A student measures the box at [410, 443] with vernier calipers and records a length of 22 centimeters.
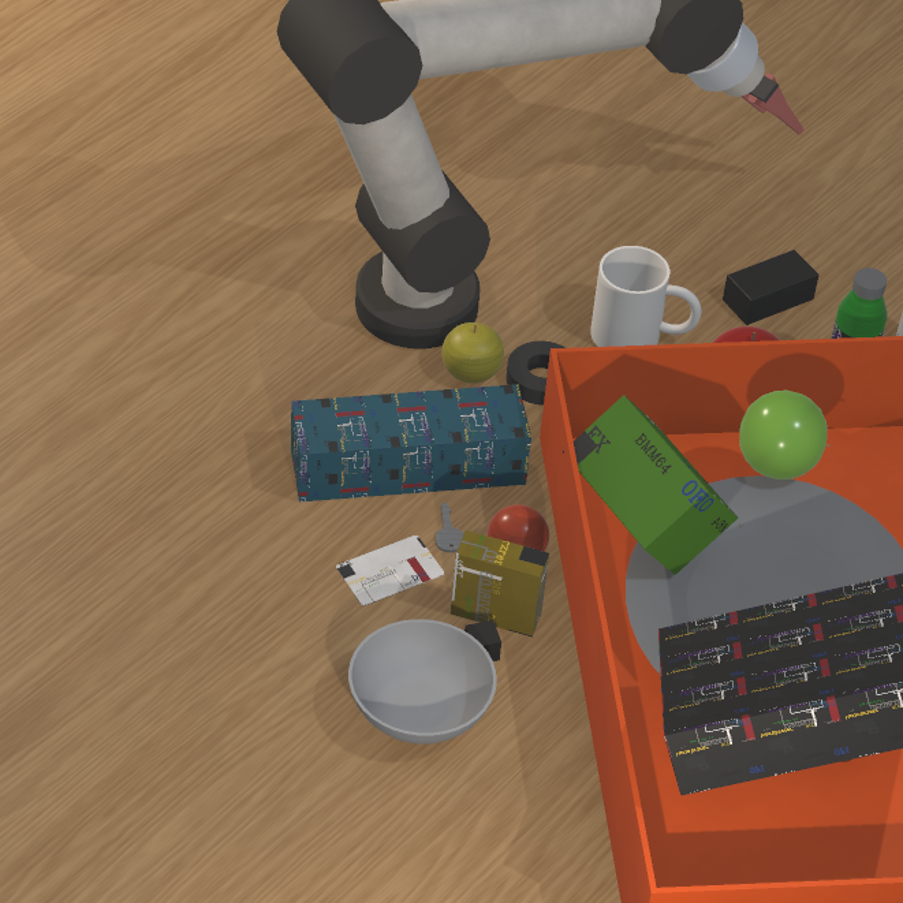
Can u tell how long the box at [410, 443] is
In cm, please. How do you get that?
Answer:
True size ≈ 22.0 cm (given)
Answer: 22.0 cm
